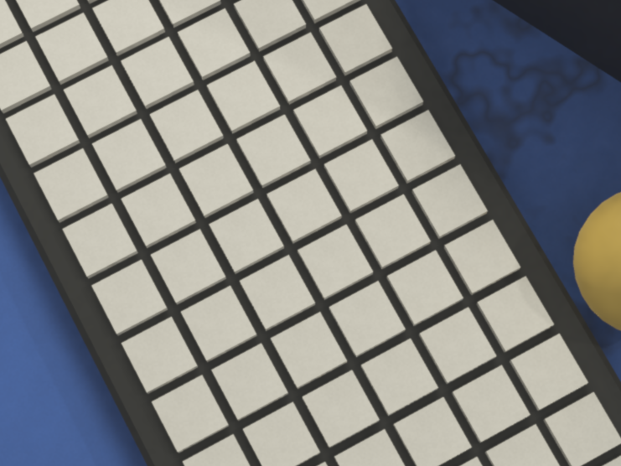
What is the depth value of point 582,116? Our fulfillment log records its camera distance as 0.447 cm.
About 0.447 meters, going by the photo. Is 0.447 cm a typo?
